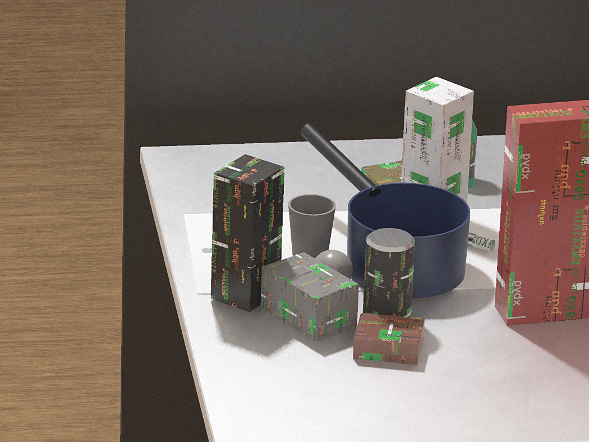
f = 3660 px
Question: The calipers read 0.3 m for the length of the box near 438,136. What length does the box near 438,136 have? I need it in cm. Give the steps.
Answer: Actual size: about 30.0 cm (your figure)
There's nothing to calculate: the length is 30.0 cm.
